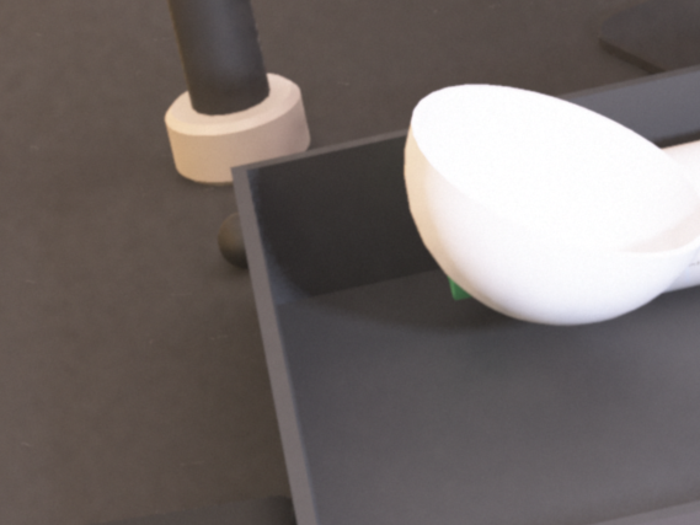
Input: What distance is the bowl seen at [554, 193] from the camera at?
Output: 1.45 m.
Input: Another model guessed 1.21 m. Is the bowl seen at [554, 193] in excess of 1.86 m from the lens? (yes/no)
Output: No.
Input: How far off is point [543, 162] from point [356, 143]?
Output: 0.11 m.
